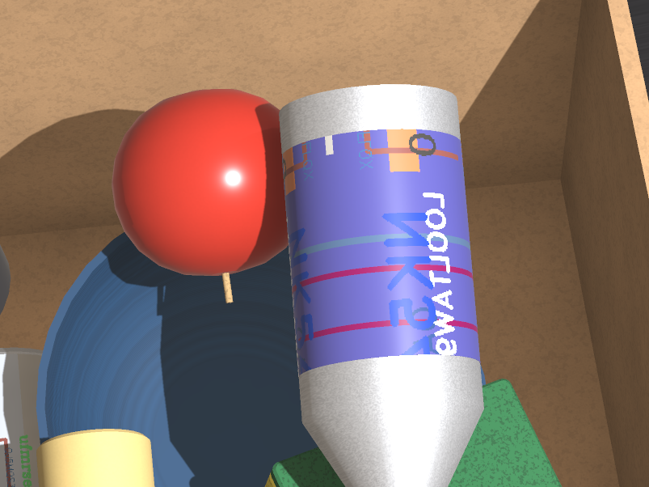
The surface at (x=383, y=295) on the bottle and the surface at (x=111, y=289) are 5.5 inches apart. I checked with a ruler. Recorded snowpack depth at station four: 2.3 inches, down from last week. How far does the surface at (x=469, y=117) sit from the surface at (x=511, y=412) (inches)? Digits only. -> 6.1
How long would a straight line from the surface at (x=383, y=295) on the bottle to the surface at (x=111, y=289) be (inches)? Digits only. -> 5.5
